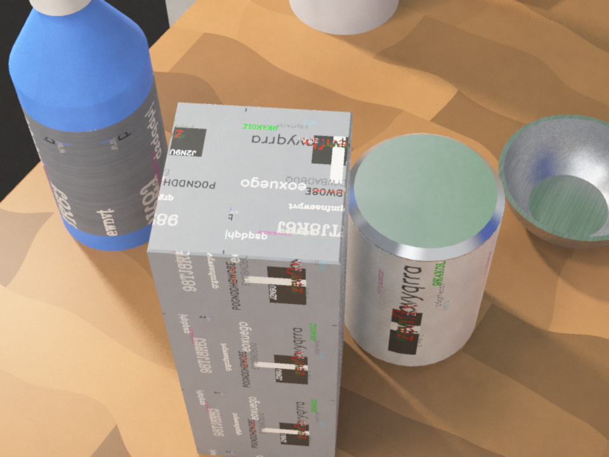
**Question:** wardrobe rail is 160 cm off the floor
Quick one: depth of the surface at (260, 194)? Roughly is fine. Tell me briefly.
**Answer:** The depth of the surface at (260, 194) is 38 cm.

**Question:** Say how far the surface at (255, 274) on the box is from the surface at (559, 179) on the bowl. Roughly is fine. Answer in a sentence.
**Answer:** The direct distance between the surface at (255, 274) on the box and the surface at (559, 179) on the bowl works out to 29 cm.

